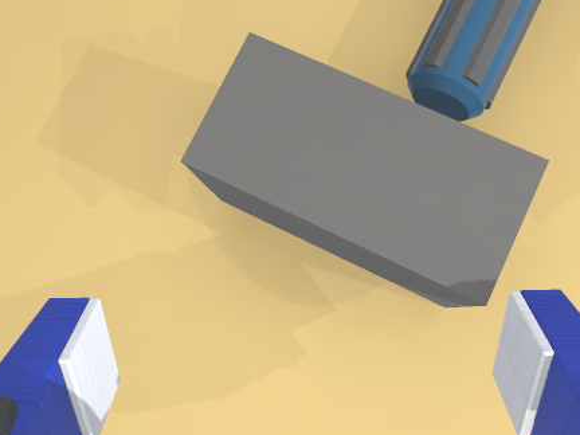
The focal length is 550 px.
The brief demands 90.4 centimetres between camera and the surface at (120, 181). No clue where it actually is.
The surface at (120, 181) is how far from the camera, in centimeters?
17.8

